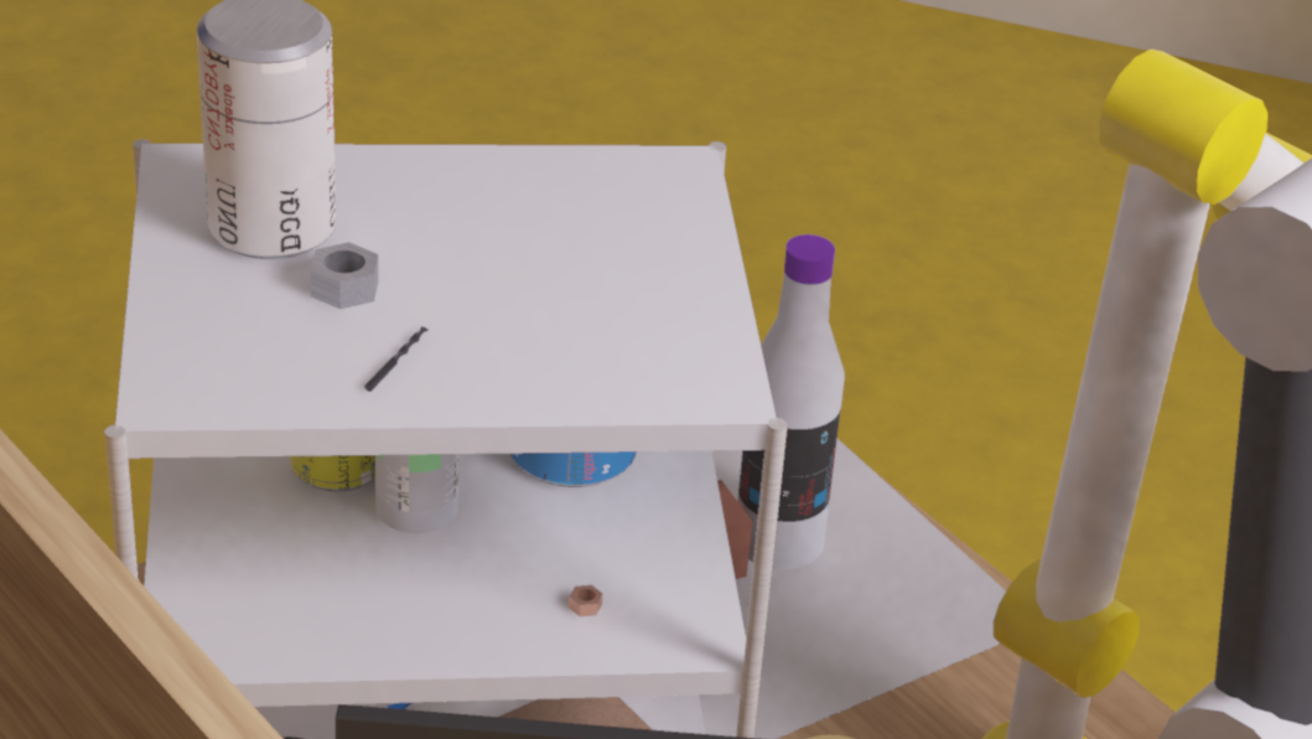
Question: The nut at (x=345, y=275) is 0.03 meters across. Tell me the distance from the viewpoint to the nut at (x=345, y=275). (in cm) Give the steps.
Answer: Actual size = 3.0 cm (as stated)
Endpoints: (311, 275), (378, 275)
Size in pixels = 378 - 311 = 67 px
Focal length ≈ 2730 px
Distance from the camera = focal length × actual size / size in pixels = 2730 × 3.0 / 67 = 122.2 cm
